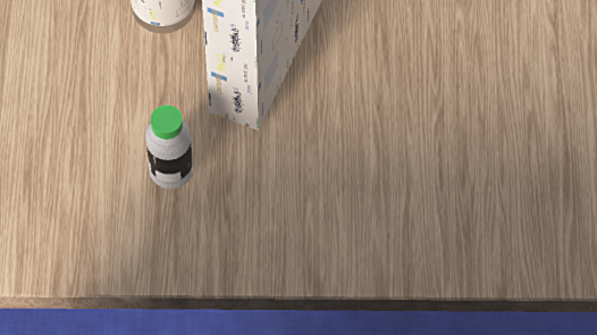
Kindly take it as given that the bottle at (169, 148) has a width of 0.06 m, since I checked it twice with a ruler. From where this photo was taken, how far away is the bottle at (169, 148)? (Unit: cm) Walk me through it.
Actual size = 6.0 cm, as given
Endpoints: (146, 148), (190, 144)
Apparent size = √((190 - 146)² + (148 - 144)²) = 44 px
Focal length ≈ 2100 px
Depth = focal length · actual size / apparent size = 2100 · 6.0 / 44 = 286.4 cm
